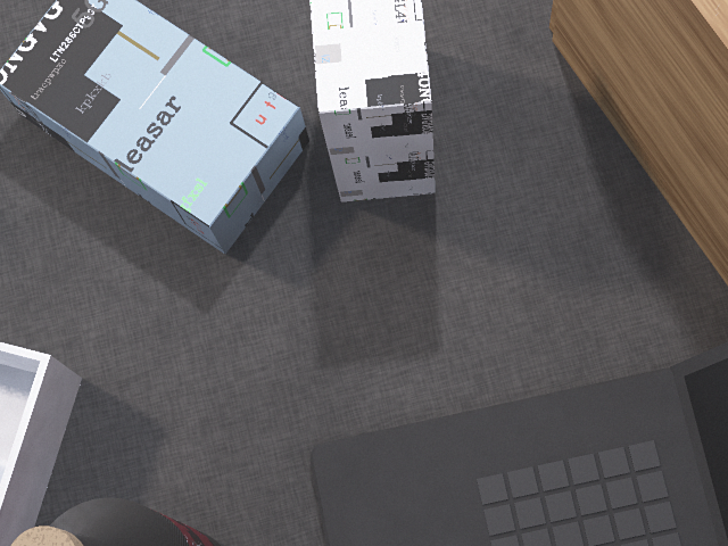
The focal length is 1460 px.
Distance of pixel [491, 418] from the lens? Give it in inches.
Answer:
around 35.4 in
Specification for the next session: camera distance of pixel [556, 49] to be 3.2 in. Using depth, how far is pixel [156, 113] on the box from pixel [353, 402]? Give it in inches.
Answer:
around 8.6 in
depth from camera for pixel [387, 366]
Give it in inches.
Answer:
around 36.4 in
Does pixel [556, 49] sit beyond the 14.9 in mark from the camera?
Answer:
yes
